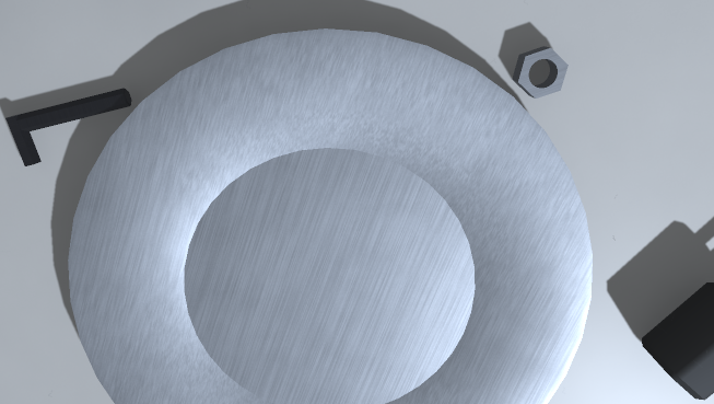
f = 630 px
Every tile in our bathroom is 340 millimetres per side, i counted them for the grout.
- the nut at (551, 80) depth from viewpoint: 283 millimetres
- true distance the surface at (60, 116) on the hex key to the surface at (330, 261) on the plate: 142 millimetres
